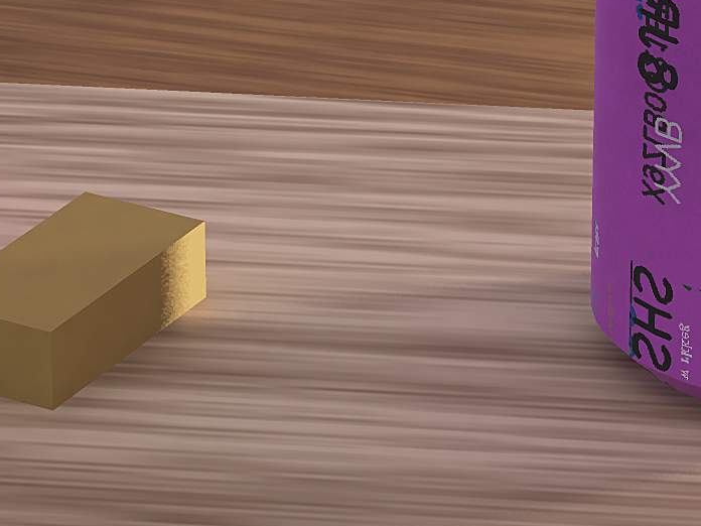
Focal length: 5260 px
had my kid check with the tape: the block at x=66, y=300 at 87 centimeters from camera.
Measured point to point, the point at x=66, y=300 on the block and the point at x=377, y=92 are 89 centimeters apart.
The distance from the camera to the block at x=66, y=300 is 87 centimeters.
